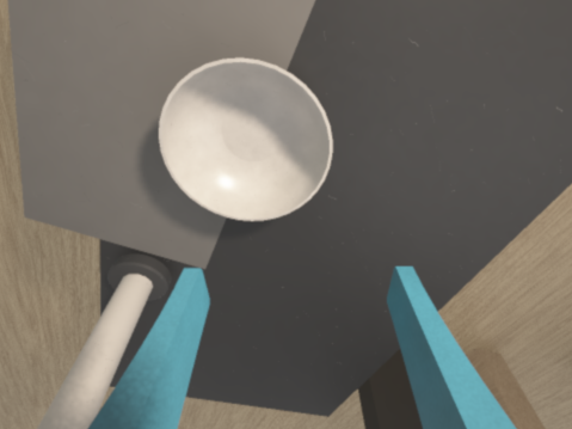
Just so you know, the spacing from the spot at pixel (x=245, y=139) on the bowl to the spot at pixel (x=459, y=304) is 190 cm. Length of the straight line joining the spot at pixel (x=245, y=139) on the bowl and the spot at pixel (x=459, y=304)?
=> 190 cm
